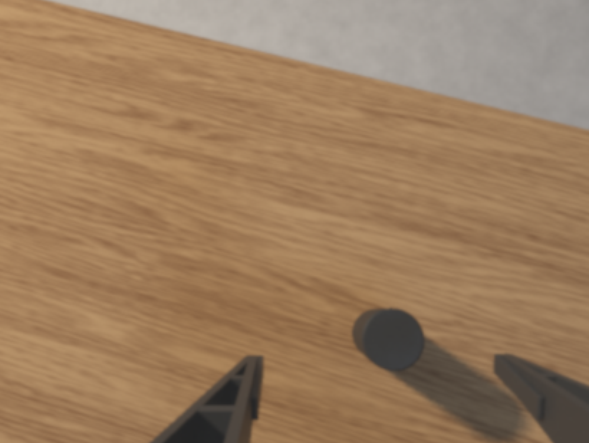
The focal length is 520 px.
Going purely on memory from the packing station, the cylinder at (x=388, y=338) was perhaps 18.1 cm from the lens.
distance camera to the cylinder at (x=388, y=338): 24.4 cm
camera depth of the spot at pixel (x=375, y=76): 134 cm
